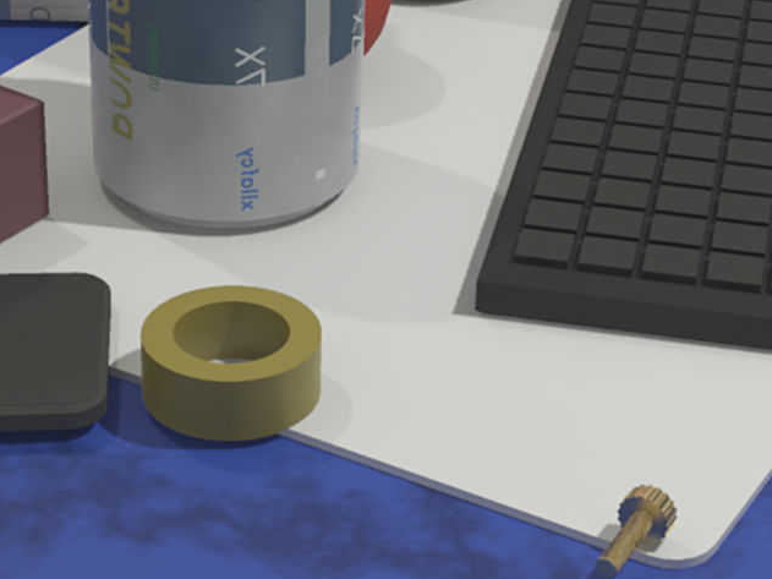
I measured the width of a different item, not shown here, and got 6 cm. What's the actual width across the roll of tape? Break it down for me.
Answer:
Depth ~ 63.6 cm
Edges: (141, 362), (321, 362)
Apparent span = 321 - 141 = 180 px
Focal length ~ 2350 px
Real span = depth * apparent span / focal length = 63.6 * 180 / 2350 = 4.9 cm
